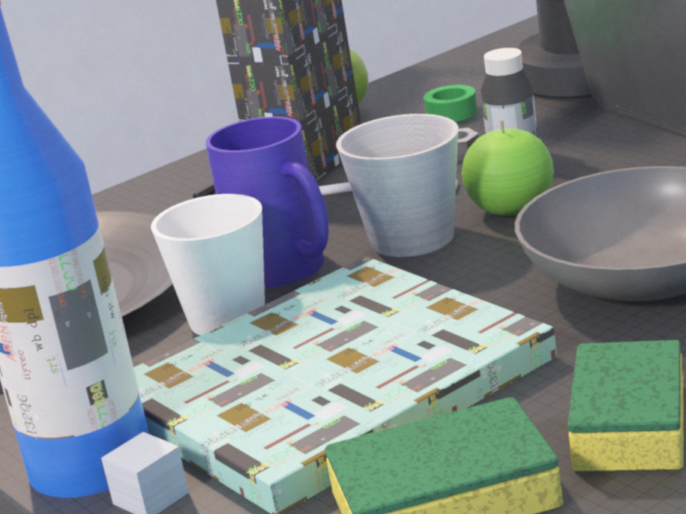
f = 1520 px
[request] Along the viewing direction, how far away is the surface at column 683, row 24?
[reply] I'd say 116.5 cm.
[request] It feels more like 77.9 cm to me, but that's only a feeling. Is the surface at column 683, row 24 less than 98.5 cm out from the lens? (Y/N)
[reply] N
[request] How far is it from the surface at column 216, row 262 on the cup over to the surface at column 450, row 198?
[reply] Approximately 19.7 cm.
